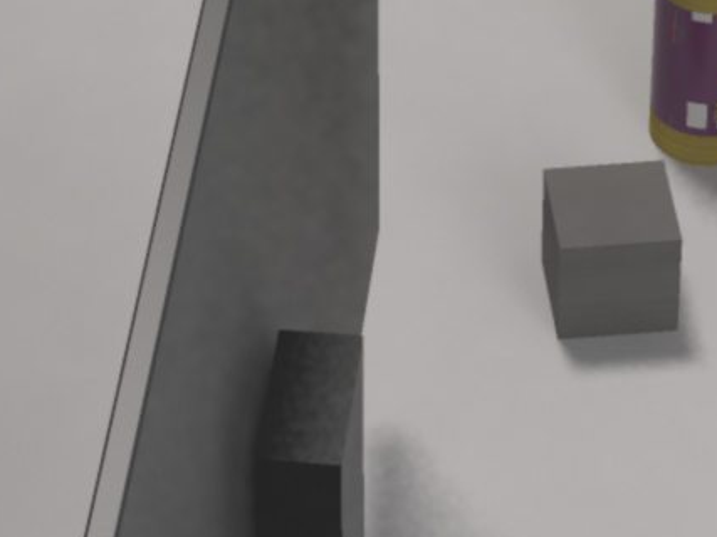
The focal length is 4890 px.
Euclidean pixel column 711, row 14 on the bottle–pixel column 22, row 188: 278 mm
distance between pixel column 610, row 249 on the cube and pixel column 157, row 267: 638 mm
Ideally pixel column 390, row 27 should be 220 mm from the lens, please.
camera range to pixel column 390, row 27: 1986 mm
